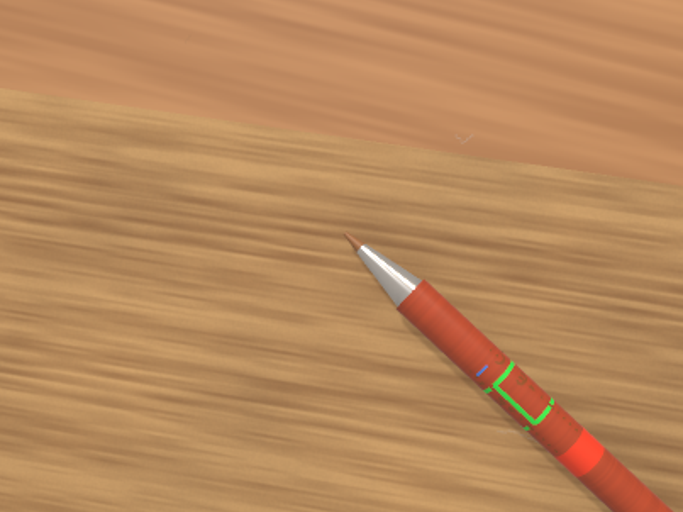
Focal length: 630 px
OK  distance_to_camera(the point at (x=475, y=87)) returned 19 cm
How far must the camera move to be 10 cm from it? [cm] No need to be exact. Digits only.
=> 9
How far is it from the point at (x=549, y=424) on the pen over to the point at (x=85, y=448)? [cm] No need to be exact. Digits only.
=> 14
